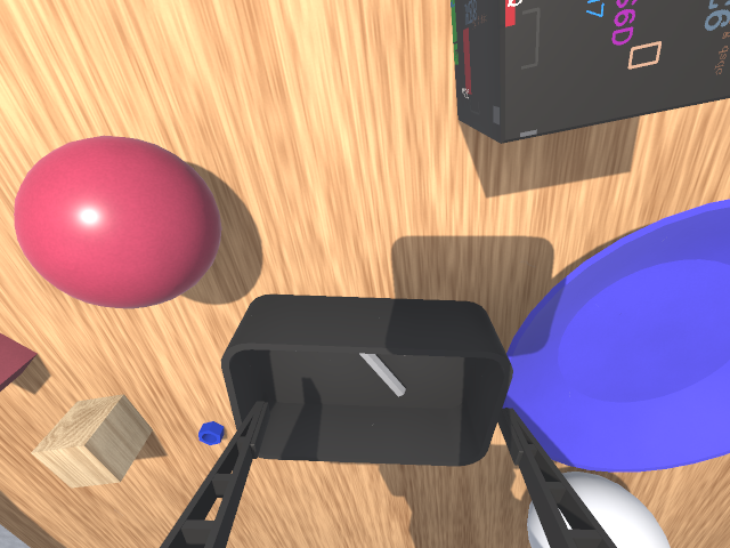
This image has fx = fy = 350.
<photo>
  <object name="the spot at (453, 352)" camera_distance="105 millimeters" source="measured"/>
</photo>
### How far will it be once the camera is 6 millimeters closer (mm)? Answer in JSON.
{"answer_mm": 99}

